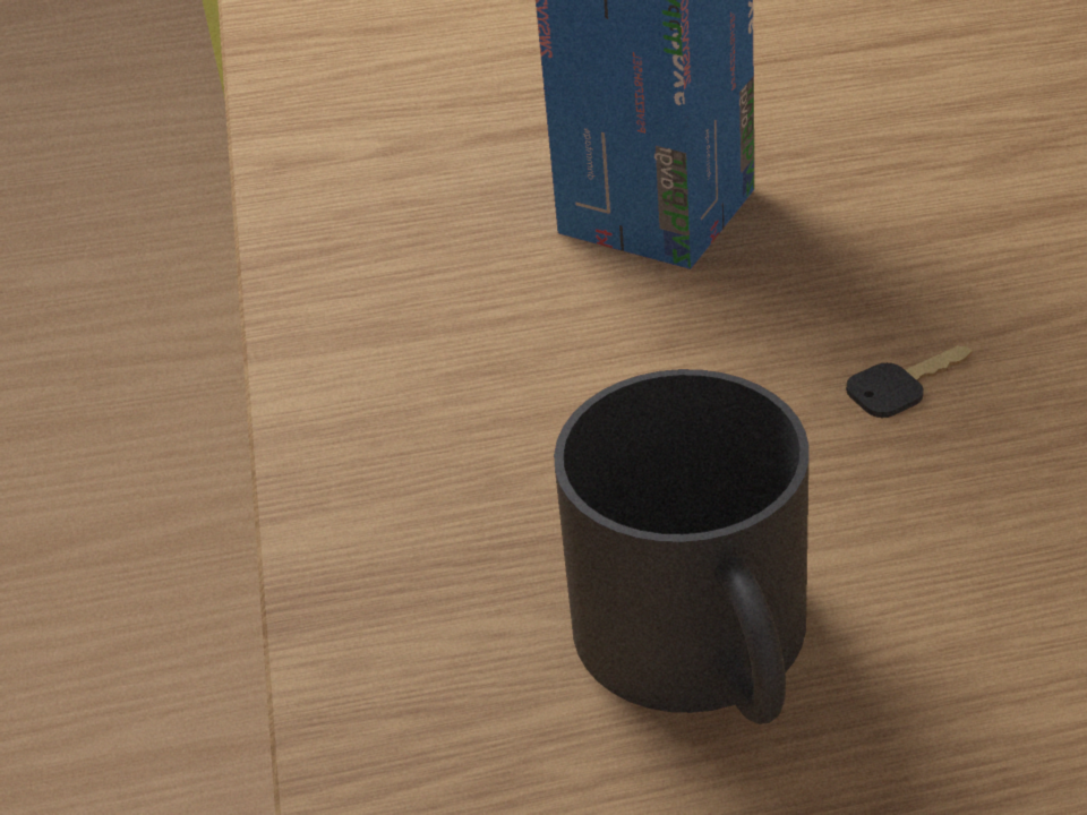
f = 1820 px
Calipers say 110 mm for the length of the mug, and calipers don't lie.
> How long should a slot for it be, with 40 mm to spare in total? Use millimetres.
150 mm
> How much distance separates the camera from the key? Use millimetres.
about 703 mm
